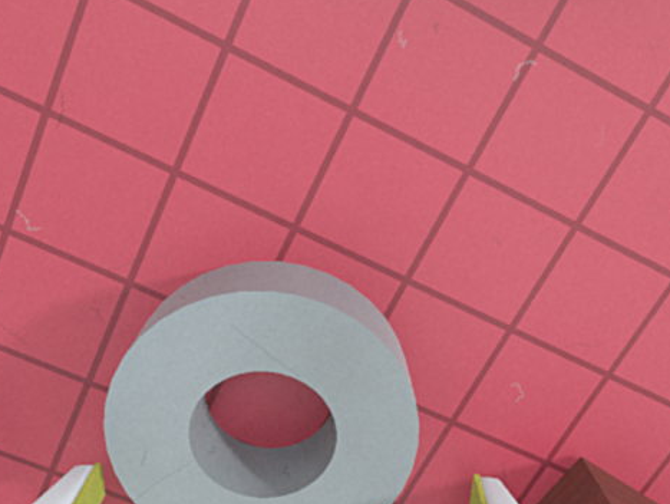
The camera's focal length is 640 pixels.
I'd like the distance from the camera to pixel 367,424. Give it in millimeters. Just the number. 136
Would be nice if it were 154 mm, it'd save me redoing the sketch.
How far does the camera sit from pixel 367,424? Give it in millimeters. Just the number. 136
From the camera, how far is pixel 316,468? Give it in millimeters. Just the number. 144
